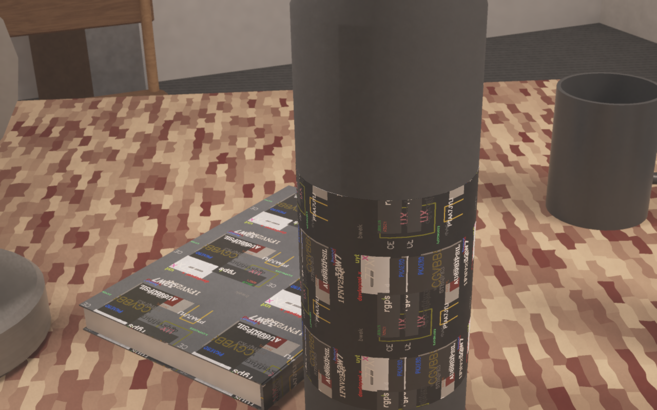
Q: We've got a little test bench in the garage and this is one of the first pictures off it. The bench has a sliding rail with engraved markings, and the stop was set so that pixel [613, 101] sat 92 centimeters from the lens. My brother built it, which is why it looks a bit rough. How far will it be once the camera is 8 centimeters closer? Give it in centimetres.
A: That would be 84 centimeters.
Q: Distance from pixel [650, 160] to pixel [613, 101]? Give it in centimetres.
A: Taking depth into account, pixel [613, 101] and pixel [650, 160] are 9 centimeters apart.
